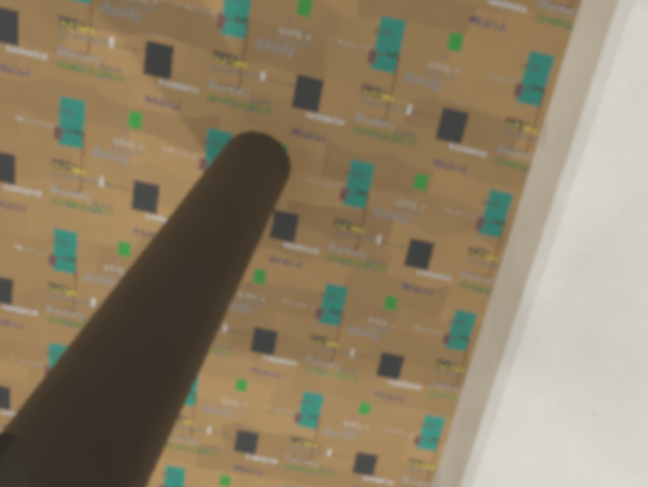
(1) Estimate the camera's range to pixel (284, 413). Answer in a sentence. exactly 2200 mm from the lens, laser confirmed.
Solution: Pixel (284, 413) sits 2200 mm from the camera.
